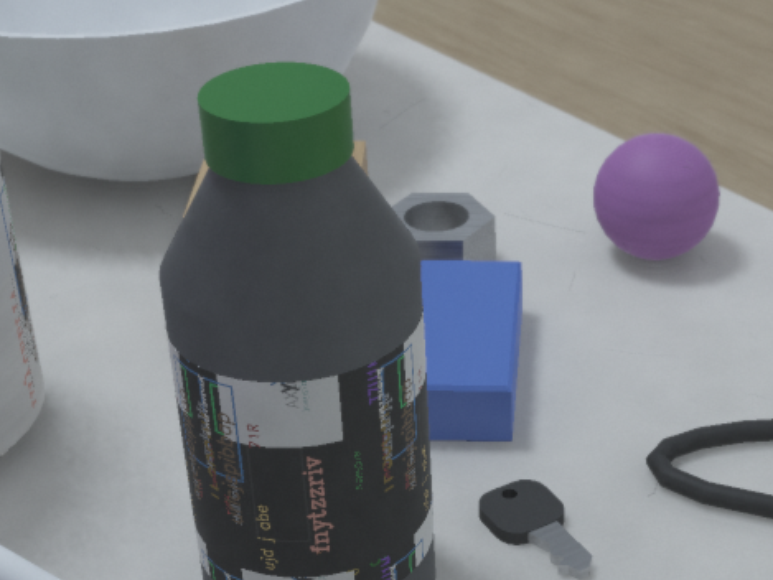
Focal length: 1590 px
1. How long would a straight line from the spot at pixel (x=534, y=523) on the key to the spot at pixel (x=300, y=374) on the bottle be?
~9.6cm.
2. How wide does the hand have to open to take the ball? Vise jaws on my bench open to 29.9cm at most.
~3.9cm.
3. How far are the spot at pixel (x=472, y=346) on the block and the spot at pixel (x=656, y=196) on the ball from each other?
~8.7cm.
